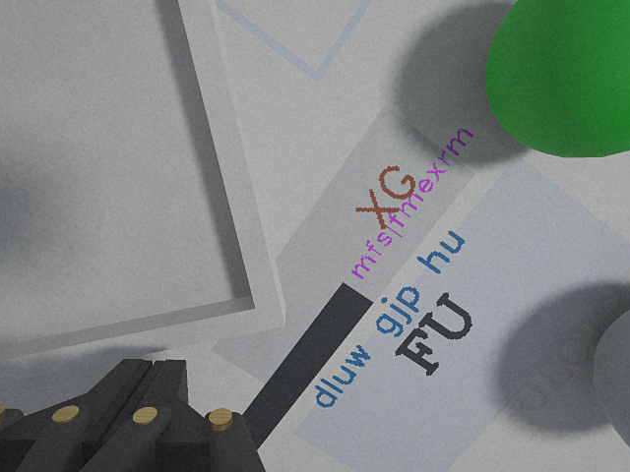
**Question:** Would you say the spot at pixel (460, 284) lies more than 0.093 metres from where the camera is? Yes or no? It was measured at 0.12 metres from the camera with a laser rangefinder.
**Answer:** Yes

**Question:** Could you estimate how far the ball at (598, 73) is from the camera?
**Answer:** 0.07 metres

